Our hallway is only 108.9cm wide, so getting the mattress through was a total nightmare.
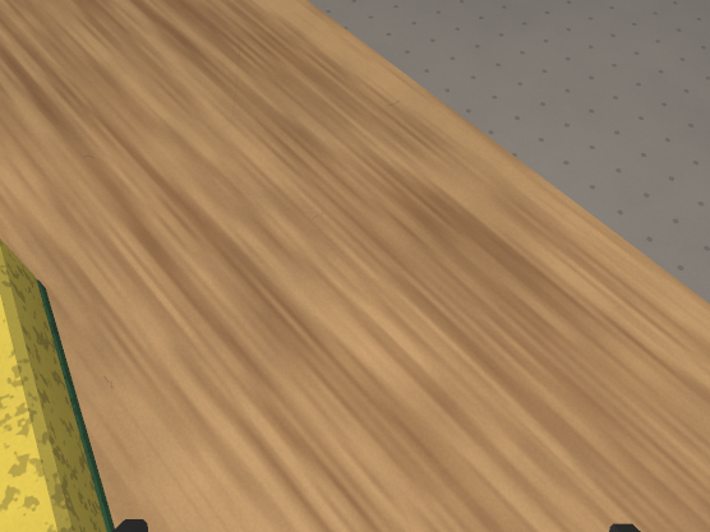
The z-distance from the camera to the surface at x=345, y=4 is 25.7cm.
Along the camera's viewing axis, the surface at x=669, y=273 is 19.1cm out.
